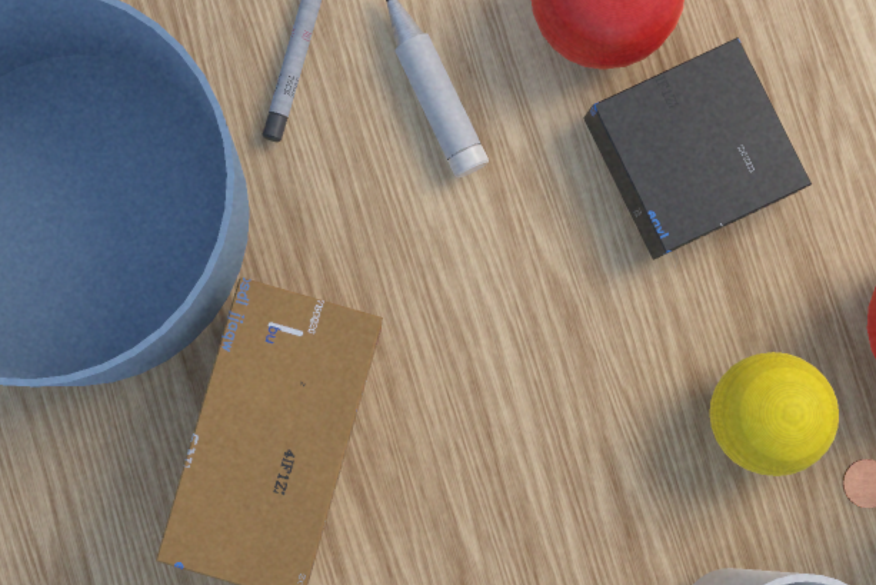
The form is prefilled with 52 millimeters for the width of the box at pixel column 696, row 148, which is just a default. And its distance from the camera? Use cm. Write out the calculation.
True size ≈ 8.0 cm
Edge pixels: (616, 185), (773, 111)
Size in the image = √((773 - 616)² + (185 - 111)²) = 174 px
Focal length ≈ 1290 px
Distance from the camera = focal length × true size / size in the image = 1290 × 8.0 / 174 = 59.3 cm
